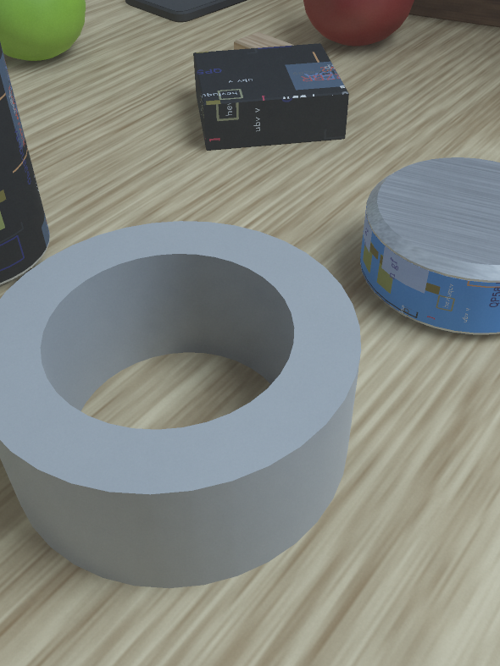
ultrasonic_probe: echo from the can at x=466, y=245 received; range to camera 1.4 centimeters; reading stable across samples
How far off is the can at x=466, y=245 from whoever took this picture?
That 1.4 centimeters doesn't fit this picture. I'd estimate 25.7 centimeters.
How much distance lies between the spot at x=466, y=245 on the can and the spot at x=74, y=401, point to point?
about 15.4 centimeters
